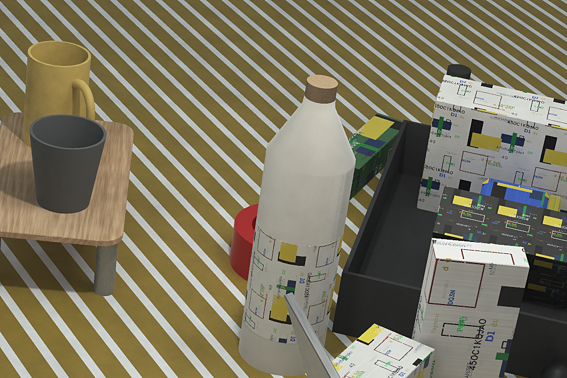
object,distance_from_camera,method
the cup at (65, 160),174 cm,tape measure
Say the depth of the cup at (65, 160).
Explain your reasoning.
Depth ≈ 174.0 cm, as given
No estimate is needed, so the answer is 174.0 cm.
